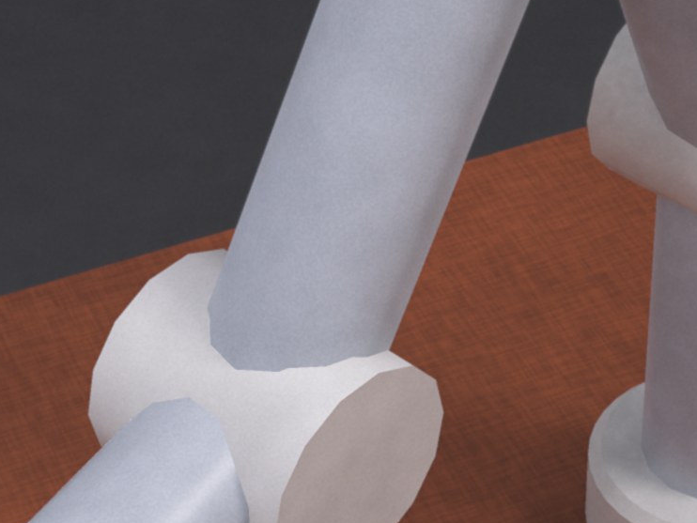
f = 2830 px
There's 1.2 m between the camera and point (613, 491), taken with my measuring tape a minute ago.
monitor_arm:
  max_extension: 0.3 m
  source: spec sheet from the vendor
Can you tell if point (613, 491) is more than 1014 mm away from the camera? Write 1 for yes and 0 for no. 1
